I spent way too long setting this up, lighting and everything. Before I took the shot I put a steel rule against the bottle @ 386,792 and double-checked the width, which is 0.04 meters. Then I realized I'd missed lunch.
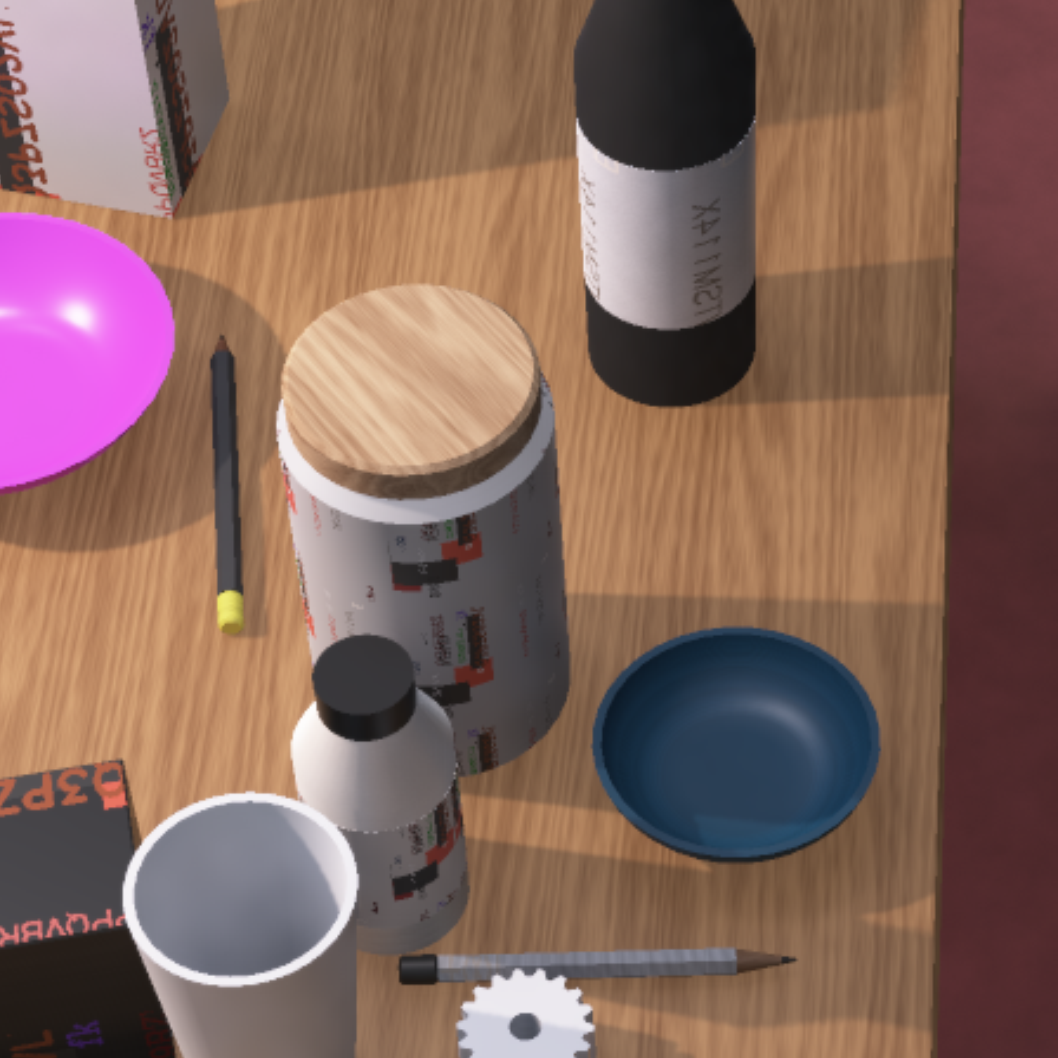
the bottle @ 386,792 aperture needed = 0.04 meters
